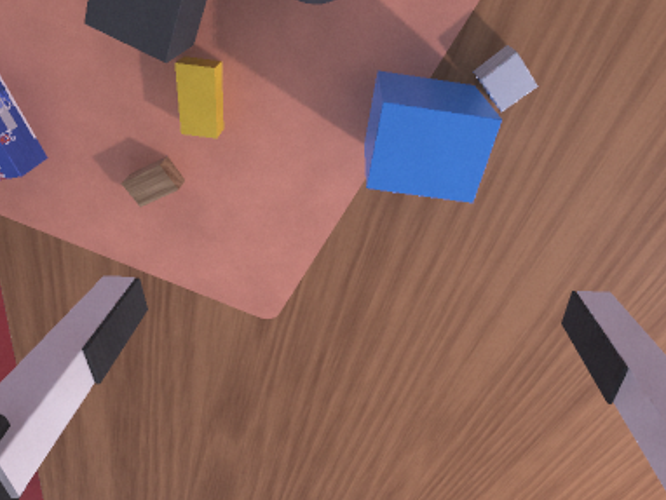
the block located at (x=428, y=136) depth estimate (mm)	267
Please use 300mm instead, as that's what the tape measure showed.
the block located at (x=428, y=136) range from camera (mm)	300
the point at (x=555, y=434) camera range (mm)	629
